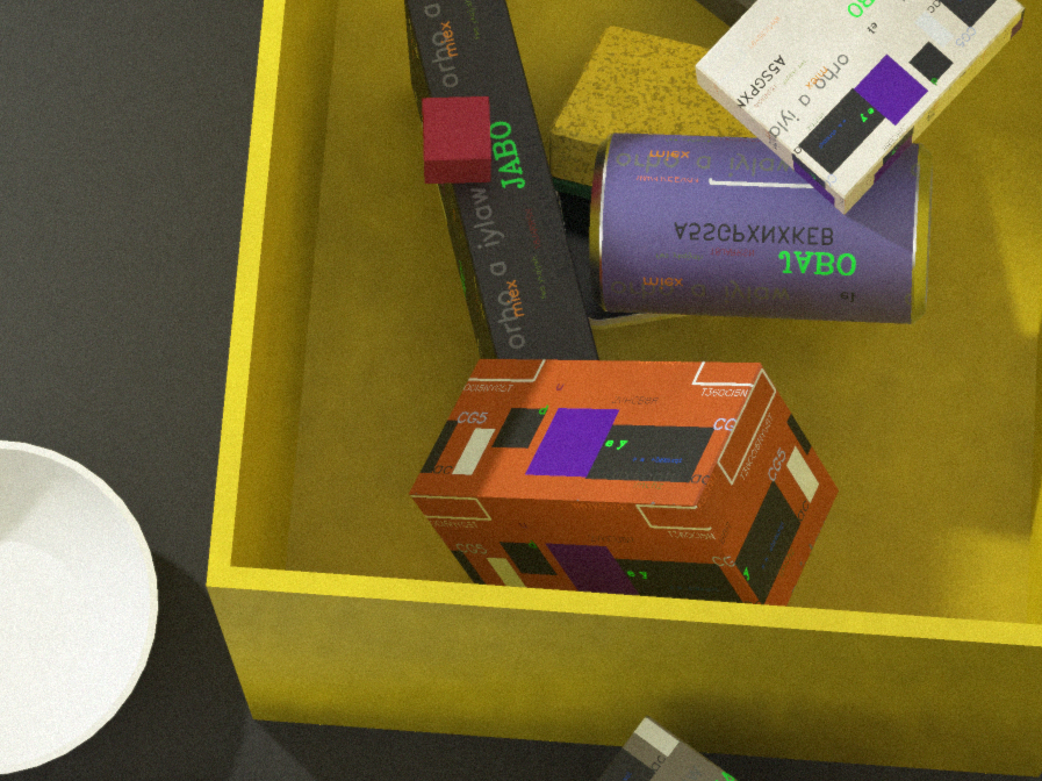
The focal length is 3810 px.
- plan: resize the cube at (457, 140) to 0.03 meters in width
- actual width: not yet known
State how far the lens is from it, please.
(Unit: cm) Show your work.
True span ≈ 2.4 cm
Endpoints: (423, 141), (489, 139)
Span in pixels = √((489 − 423)² + (141 − 139)²) = 66 px
Distance = focal length × true span ÷ span in pixels = 3810 × 2.4 ÷ 66 = 138.5 cm
